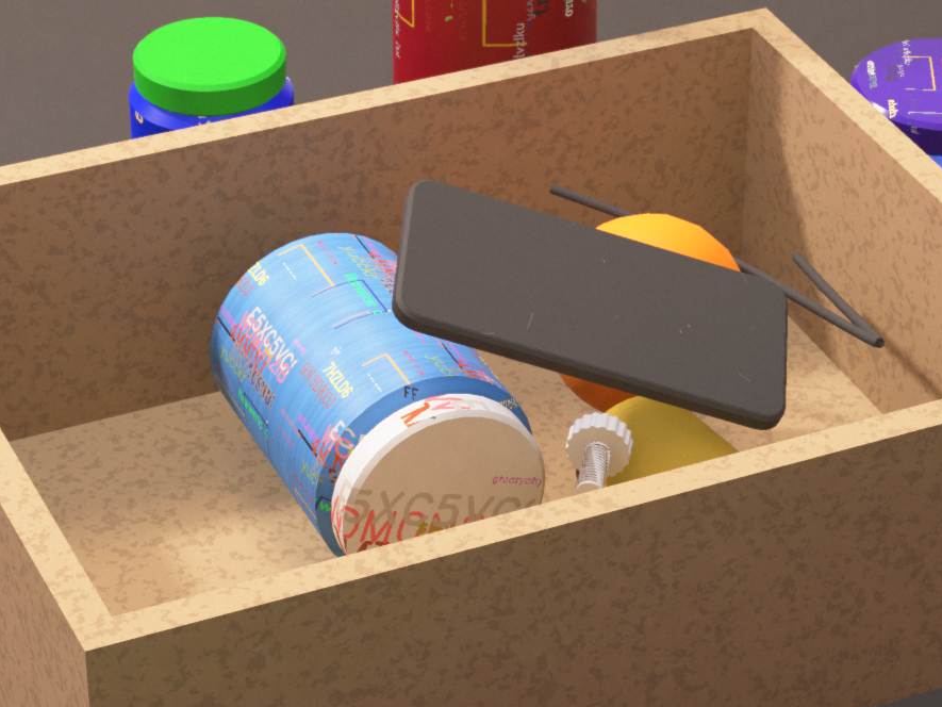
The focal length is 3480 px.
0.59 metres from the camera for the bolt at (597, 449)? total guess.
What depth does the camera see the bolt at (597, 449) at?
It's about 1.28 metres away.
